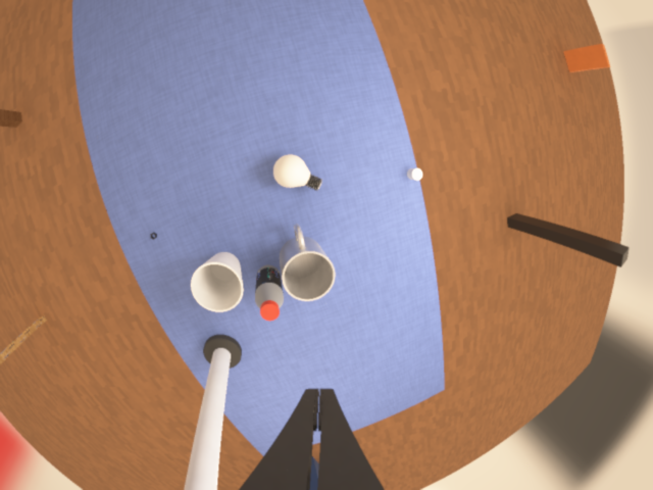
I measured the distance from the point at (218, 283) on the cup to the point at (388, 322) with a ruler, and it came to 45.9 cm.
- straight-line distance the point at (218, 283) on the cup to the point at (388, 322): 45.9 cm
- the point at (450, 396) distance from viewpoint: 237.3 cm
